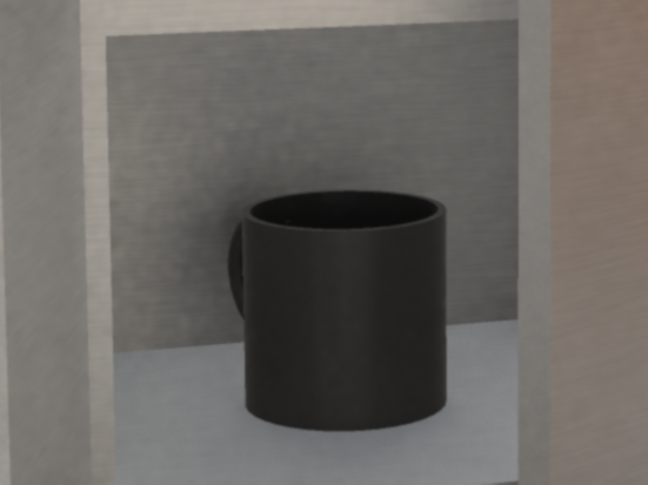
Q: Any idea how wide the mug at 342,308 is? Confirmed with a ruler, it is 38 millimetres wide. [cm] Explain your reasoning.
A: Physical size = 3.8 cm (given)
Answer: 3.8 cm
